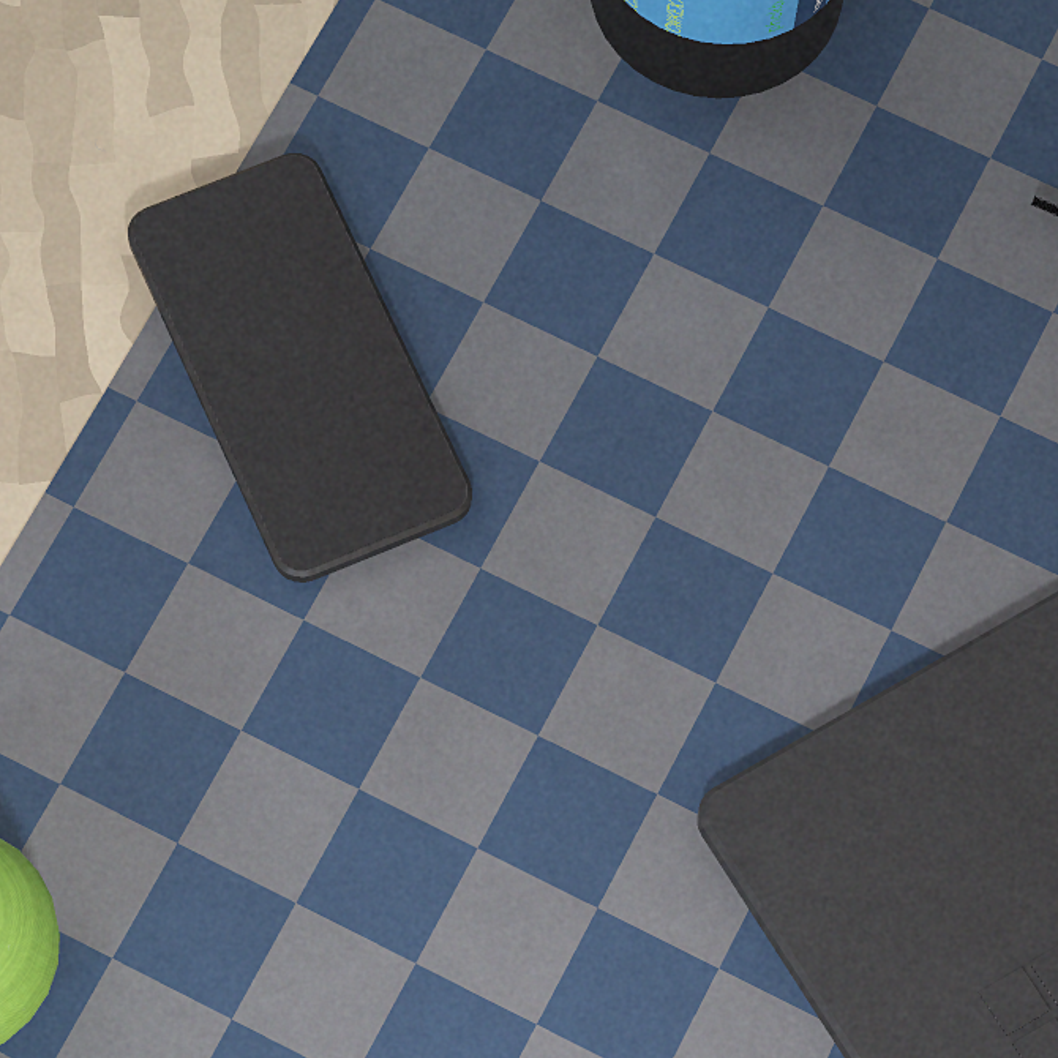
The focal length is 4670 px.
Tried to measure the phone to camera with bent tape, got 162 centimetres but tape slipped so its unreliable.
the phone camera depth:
154 centimetres
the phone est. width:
7 centimetres
